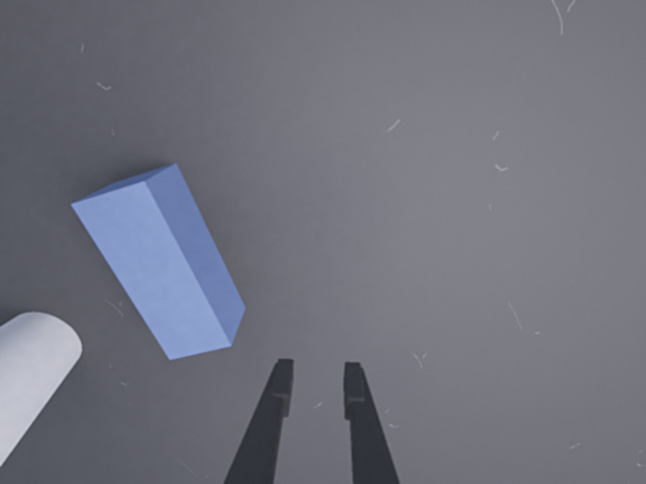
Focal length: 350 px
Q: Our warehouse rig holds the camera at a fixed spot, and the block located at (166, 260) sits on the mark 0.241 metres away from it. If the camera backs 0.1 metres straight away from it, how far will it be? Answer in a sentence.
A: That comes to 0.341 metres.
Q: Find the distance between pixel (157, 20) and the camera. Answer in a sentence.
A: Pixel (157, 20) sits 0.223 metres from the camera.
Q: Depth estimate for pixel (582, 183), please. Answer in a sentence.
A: Pixel (582, 183) has a depth from the camera of 0.26 metres.
